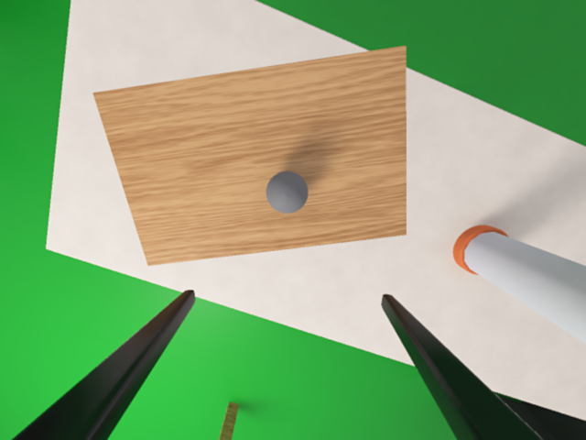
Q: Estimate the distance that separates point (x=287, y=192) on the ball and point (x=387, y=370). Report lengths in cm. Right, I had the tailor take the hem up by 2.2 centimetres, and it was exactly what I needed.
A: 143.9
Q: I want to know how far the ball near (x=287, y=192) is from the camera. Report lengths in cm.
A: 33.2
